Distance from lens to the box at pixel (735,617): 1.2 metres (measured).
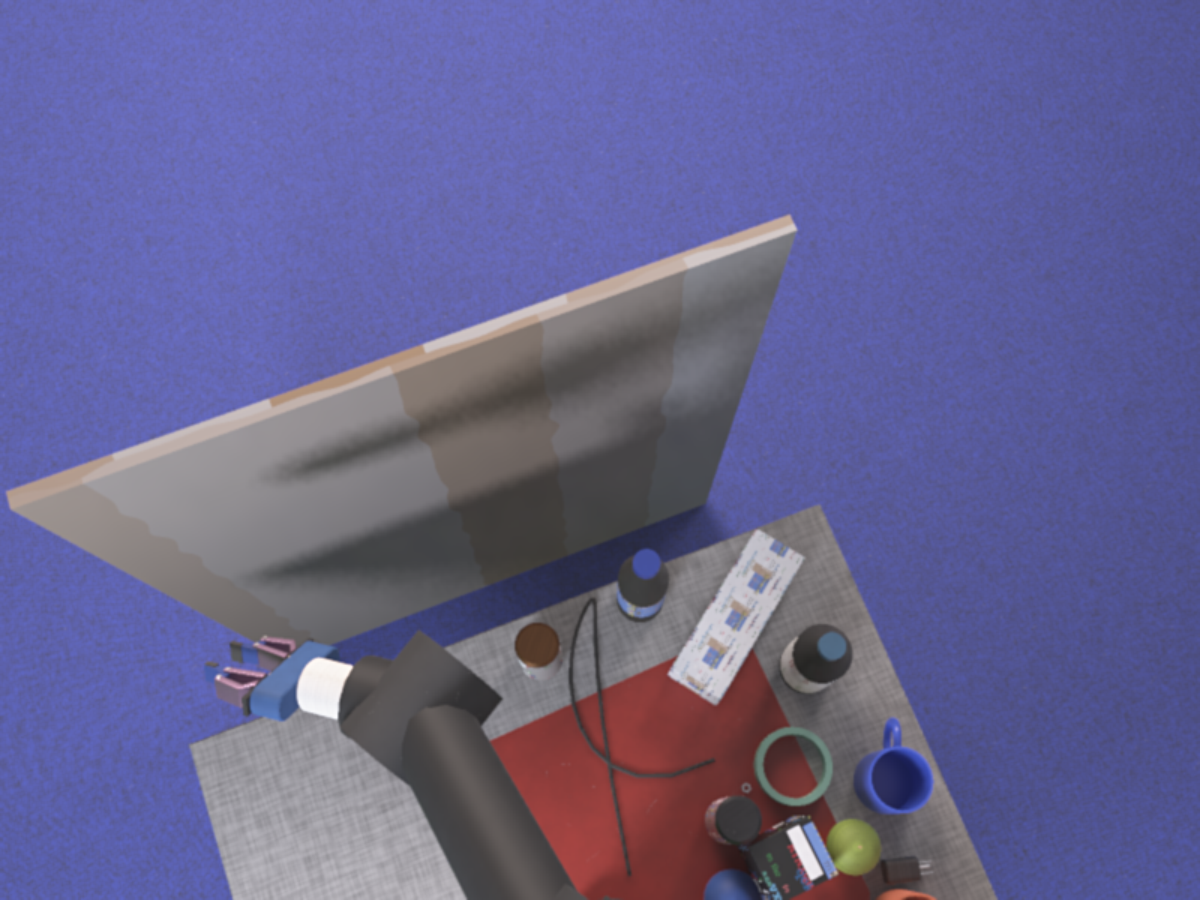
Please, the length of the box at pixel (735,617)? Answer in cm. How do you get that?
Depth: about 120.0 cm, as given
Edge pixels: (692, 689), (779, 544)
Apparent span = sqrt((779 - 692)^2 + (689 - 544)^2) = 169 px
Focal length: about 1260 px
Actual span = depth * apparent span / focal length = 120.0 * 169 / 1260 = 16.1 cm
